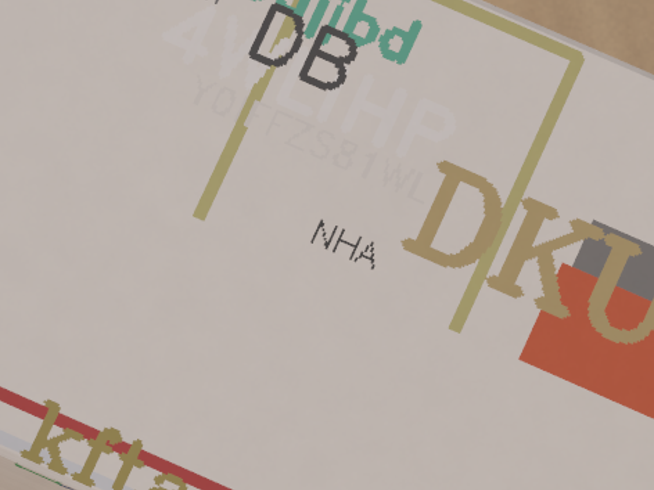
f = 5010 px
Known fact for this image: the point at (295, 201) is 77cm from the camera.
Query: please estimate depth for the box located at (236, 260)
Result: approx. 76.8cm
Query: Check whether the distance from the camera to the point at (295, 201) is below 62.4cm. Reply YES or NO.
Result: NO
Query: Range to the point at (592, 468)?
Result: approx. 76.1cm
